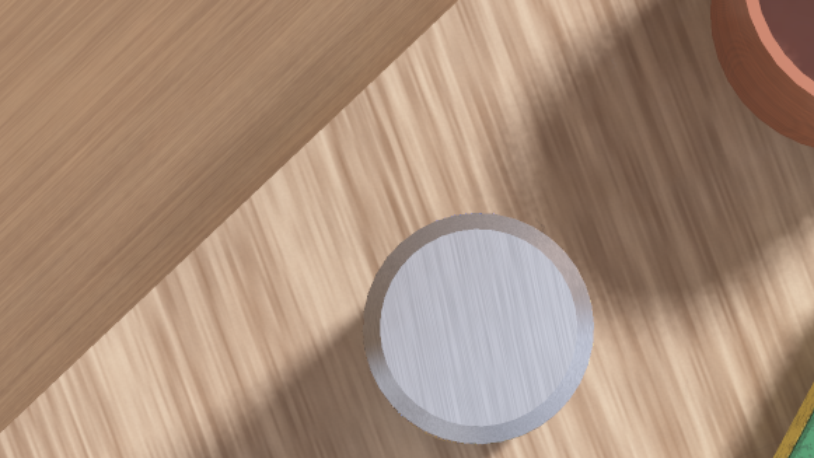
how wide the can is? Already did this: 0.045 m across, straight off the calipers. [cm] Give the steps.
Real size ≈ 4.5 cm, as given
There's nothing to calculate: the width is 4.5 cm.
